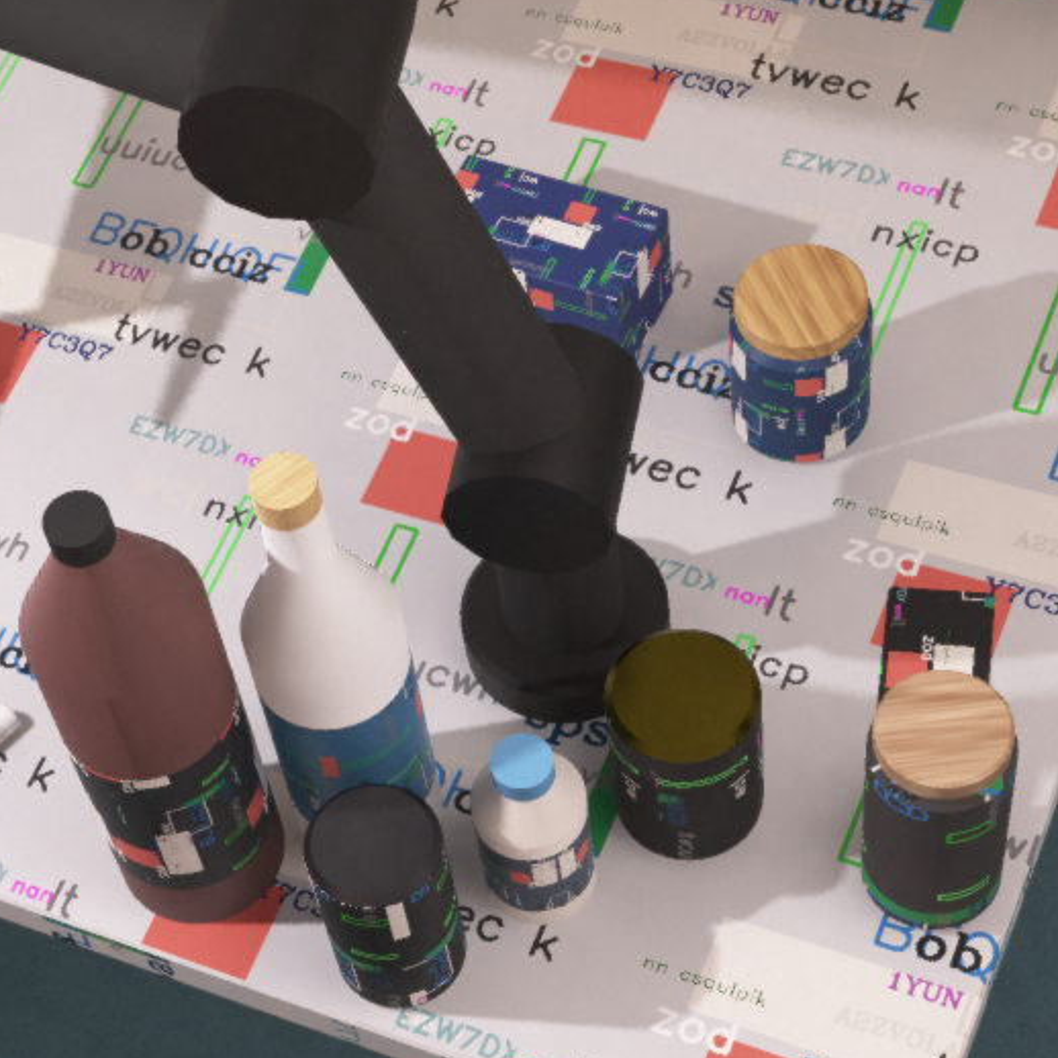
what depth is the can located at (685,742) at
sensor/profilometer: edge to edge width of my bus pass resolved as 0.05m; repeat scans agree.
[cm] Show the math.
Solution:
Real span ≈ 7.2 cm
Endpoints: (608, 746), (761, 742)
Apparent span = sqrt((761 - 608)^2 + (746 - 742)^2) = 153 px
Focal length ≈ 2800 px
Distance from the camera = focal length * real span / apparent span = 2800 * 7.2 / 153 = 131.8 cm
